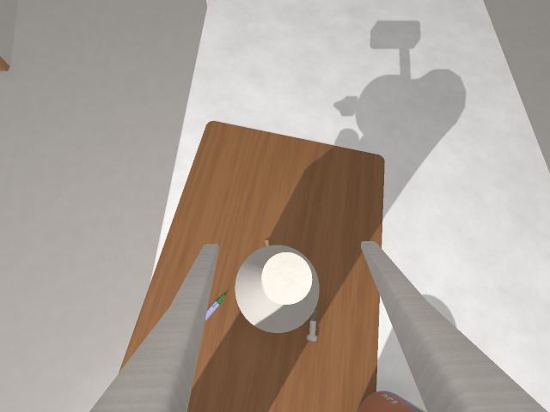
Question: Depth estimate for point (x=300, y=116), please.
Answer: 18 inches from the camera.

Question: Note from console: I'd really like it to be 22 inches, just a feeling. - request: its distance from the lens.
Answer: It's about 18 inches away.

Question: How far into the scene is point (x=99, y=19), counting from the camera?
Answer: It's about 65 inches away.

